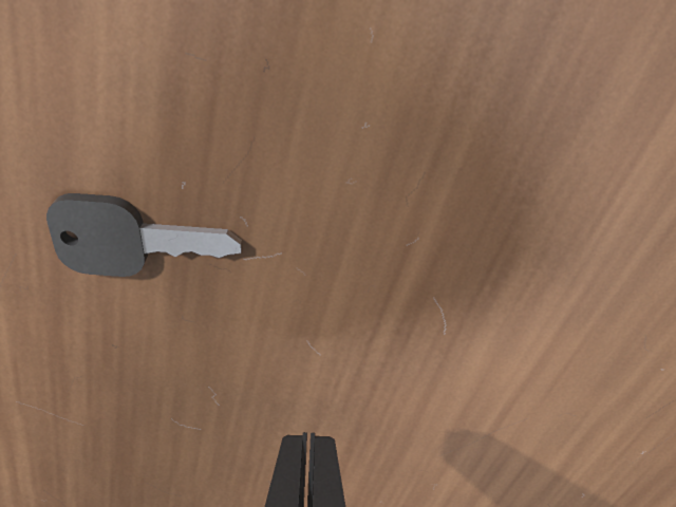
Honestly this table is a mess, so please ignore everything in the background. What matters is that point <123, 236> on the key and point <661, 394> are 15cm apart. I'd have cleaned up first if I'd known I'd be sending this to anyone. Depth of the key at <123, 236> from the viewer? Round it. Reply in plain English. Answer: The depth at the key at <123, 236> is 14cm.
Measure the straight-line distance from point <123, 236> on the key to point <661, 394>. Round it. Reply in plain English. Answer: The 3D distance between point <123, 236> on the key and point <661, 394> comes to 15cm.
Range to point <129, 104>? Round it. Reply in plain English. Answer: Point <129, 104> has a depth from the camera of 12cm.
